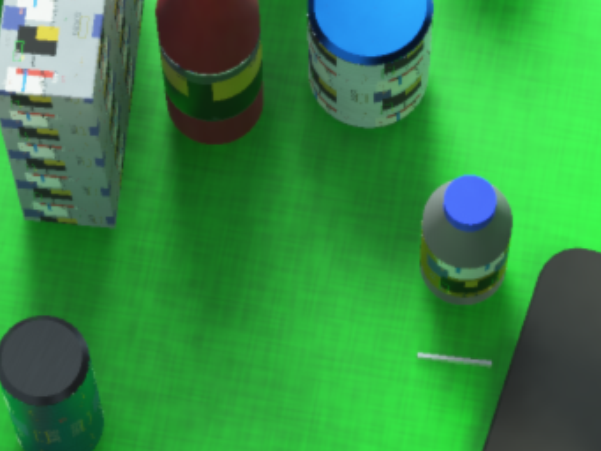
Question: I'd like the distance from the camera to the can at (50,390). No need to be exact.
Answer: 191 centimetres

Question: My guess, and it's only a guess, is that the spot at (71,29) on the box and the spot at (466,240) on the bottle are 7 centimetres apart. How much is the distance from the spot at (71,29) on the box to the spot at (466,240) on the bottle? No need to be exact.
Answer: 26 centimetres

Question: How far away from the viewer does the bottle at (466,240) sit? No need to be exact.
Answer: 198 centimetres

